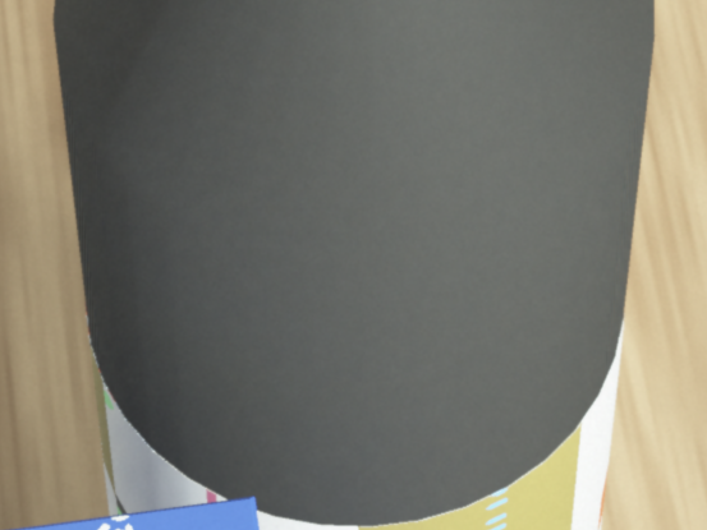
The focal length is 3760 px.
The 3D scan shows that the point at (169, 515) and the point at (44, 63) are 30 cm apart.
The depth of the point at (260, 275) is 53.4 cm.
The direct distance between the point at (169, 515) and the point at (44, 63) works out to 30 cm.
